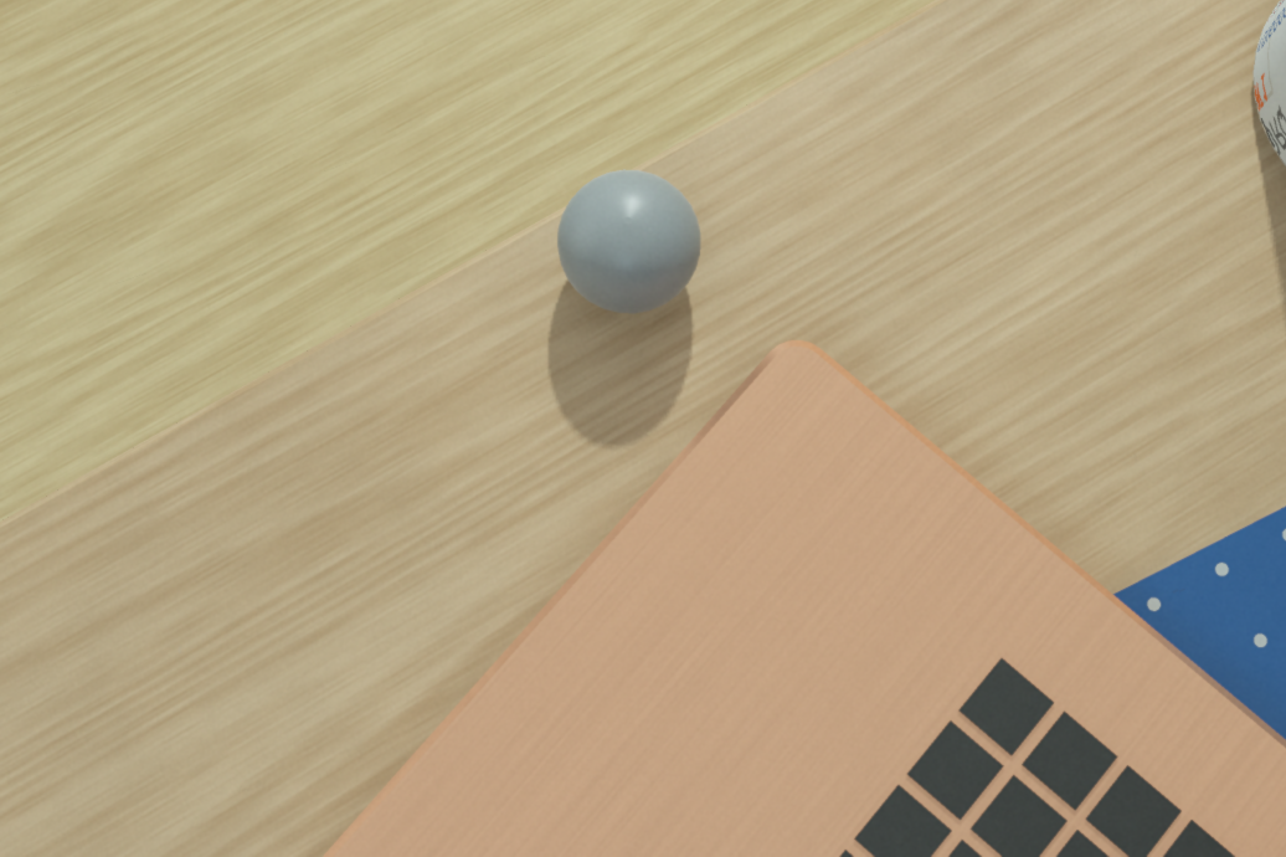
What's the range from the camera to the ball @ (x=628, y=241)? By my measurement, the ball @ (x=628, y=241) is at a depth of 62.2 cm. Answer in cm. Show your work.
Distance ~ 62.2 cm (from the question)
So the depth is 62.2 cm.
